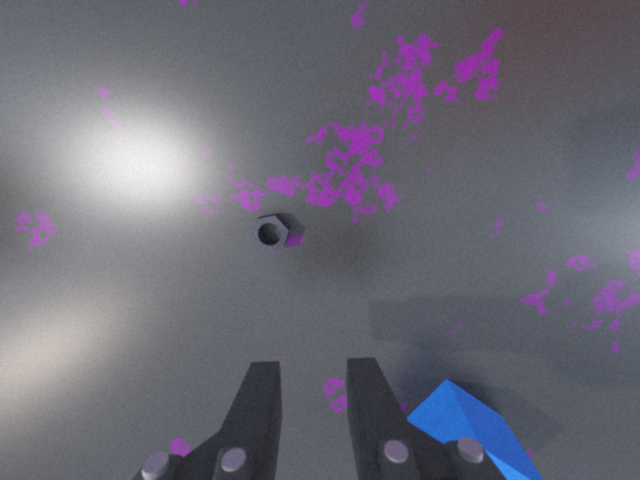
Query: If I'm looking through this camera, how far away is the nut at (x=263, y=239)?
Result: 13.6 centimetres
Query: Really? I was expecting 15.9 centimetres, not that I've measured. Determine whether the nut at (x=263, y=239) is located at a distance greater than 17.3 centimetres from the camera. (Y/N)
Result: N
